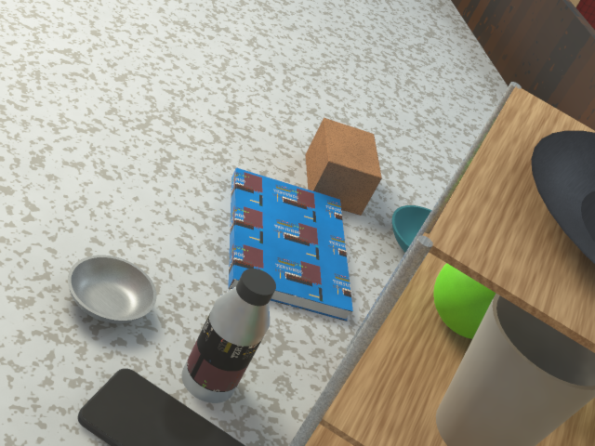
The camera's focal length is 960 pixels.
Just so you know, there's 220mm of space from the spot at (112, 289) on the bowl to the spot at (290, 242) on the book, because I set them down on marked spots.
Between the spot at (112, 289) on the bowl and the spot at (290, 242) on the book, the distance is 220mm.
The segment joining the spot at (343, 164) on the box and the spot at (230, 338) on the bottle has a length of 370mm.
